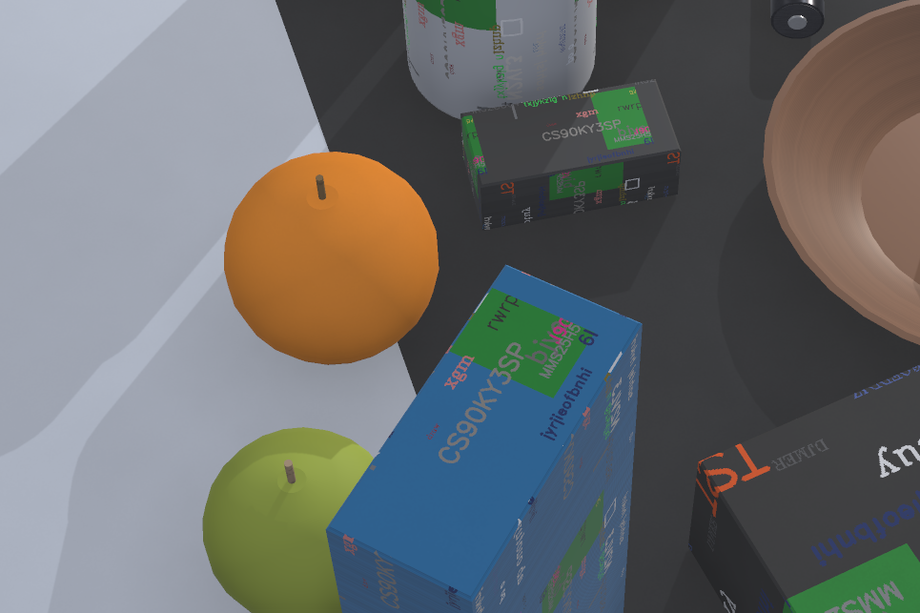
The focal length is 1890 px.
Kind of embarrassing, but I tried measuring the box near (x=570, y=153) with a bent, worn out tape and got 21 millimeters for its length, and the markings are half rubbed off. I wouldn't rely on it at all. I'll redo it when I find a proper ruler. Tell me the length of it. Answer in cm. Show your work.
Distance from the camera ≈ 69.0 cm
Endpoints: (467, 172), (674, 135)
Span in the image = √((674 - 467)² + (172 - 135)²) = 210 px
Actual span = distance from the camera · span in the image / focal length = 69.0 · 210 / 1890 = 7.7 cm
